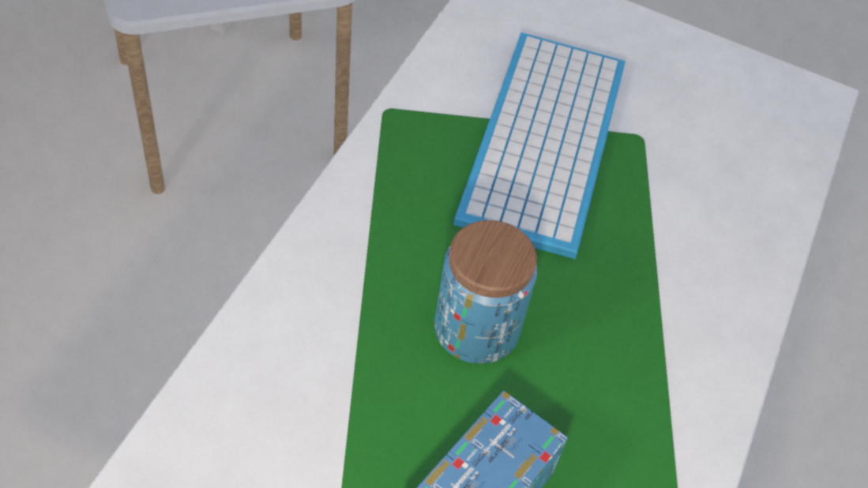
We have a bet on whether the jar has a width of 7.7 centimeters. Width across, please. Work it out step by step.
Depth ~ 94.5 cm
Opposite edges: (441, 284), (530, 299)
Apparent size = sqrt((530 - 441)**2 + (299 - 284)**2) = 90 px
Focal length ~ 1070 px
True size = depth * apparent size / focal length = 94.5 * 90 / 1070 = 7.9 cm
